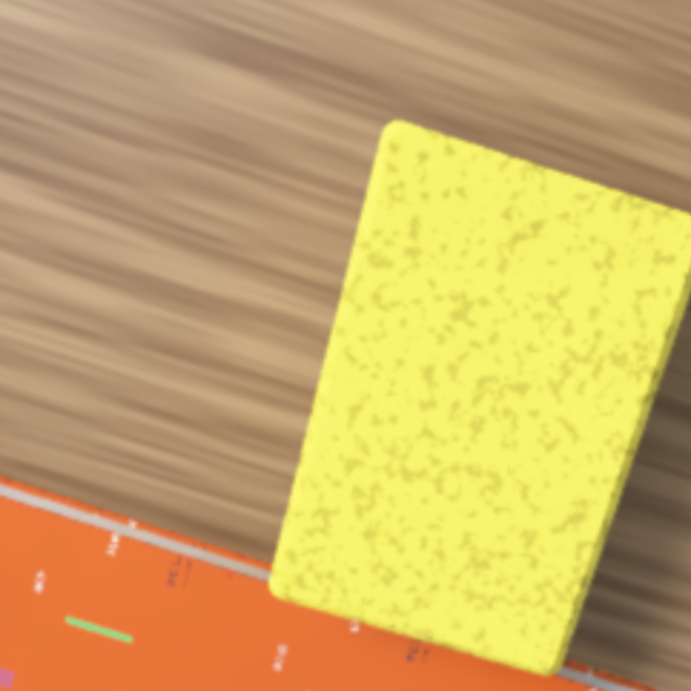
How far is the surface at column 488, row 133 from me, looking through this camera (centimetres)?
Approx. 22.4 cm
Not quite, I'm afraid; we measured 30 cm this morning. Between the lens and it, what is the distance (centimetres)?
30 cm
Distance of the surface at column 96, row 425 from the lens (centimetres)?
Approx. 33.2 cm
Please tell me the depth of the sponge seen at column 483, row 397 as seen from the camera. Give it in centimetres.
Approx. 26.5 cm
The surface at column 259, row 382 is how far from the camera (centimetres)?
Approx. 32.1 cm
